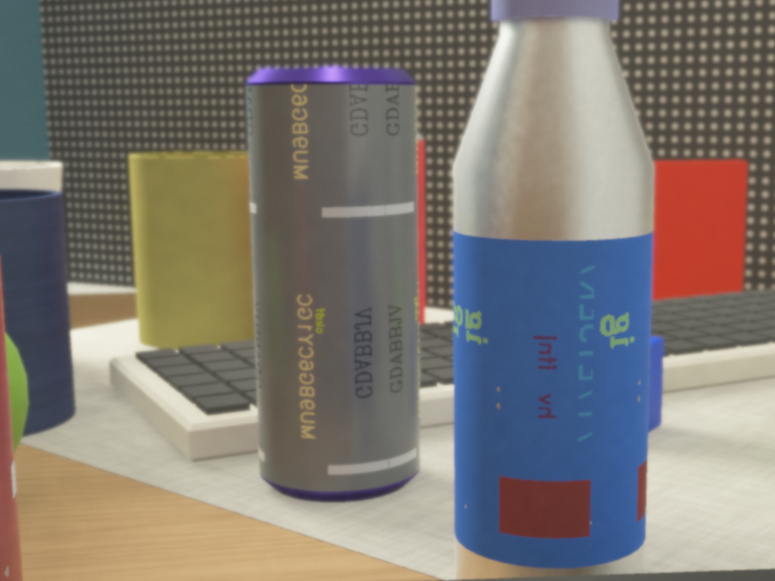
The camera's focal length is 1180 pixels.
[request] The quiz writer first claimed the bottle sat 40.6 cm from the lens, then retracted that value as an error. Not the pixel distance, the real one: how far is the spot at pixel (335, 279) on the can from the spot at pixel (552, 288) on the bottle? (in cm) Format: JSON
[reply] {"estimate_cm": 10.5}
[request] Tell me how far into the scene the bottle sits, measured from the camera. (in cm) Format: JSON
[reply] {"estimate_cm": 26.8}
